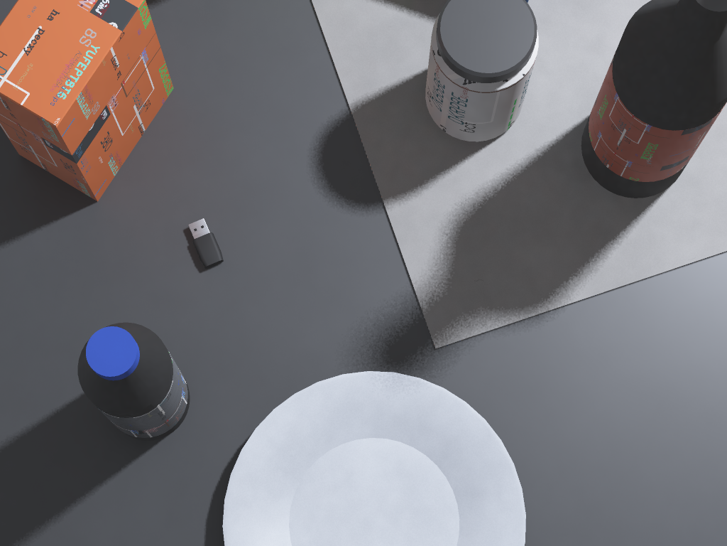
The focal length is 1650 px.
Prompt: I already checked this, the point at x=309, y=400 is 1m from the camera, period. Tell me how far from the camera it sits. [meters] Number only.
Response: 1

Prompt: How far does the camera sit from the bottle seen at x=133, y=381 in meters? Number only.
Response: 0.885

